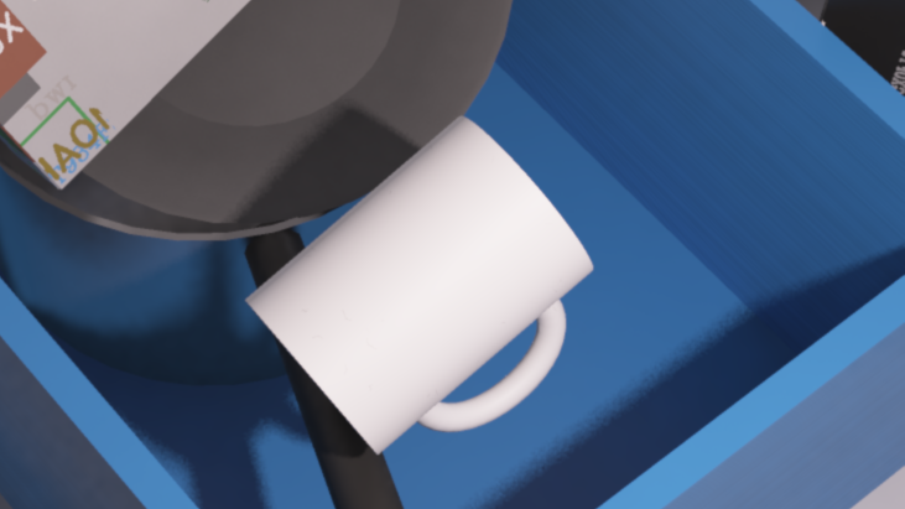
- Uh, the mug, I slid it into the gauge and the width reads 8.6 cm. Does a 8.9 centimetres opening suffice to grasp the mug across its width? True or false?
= True.
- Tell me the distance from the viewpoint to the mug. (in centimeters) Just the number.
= 70.7
